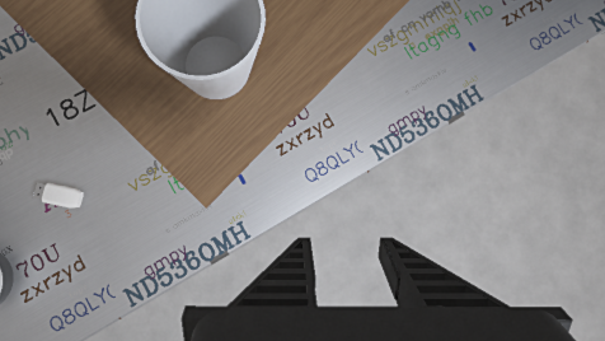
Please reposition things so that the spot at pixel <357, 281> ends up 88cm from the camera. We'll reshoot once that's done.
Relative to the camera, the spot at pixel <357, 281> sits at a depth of 99cm.
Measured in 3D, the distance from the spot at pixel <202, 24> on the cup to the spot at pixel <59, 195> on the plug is 20cm.
